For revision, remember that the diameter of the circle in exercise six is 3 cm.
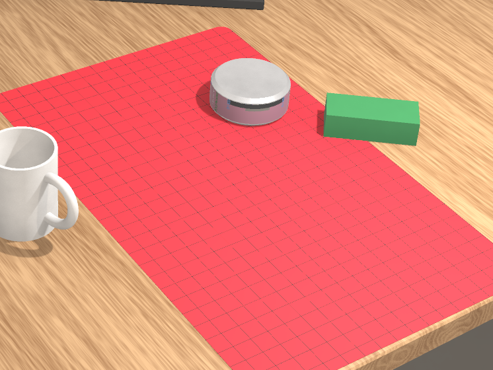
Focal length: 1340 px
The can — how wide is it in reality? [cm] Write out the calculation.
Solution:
Depth: about 140.3 cm
Edges: (210, 91), (289, 91)
Span in the image = 289 - 210 = 79 px
Physical span = depth * span in the image / focal length = 140.3 * 79 / 1340 = 8.3 cm
